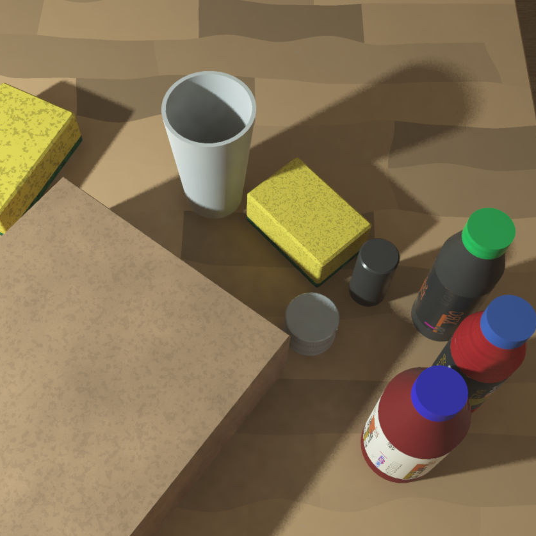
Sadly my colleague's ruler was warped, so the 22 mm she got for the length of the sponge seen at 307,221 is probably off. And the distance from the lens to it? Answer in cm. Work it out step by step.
Real span: about 9.3 cm
Edge pixels: (266, 179), (349, 261)
Span in the image = sqrt((349 - 266)^2 + (261 - 179)^2) = 117 px
Focal length: about 750 px
Depth = focal length * real span / span in the image = 750 * 9.3 / 117 = 59.6 cm
